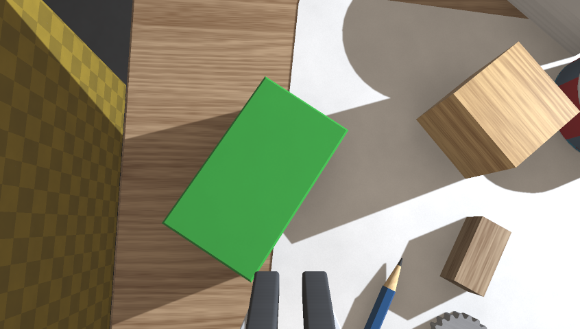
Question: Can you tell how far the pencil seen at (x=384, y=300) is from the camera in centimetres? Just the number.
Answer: 26

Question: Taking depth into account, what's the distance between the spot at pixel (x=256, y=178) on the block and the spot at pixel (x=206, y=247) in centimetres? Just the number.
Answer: 5

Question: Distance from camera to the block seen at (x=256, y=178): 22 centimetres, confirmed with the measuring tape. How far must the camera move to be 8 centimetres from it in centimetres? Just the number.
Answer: 14

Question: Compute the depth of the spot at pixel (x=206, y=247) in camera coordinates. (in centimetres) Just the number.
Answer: 21

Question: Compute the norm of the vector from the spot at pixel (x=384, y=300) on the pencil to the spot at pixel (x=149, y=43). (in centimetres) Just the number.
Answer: 25

